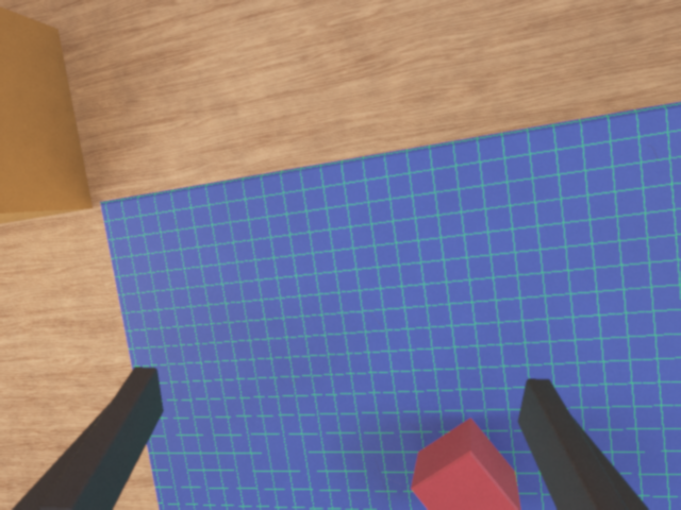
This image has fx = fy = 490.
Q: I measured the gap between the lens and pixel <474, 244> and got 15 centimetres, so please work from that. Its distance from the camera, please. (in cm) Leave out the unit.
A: 15
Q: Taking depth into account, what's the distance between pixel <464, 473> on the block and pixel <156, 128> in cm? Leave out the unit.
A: 101.4
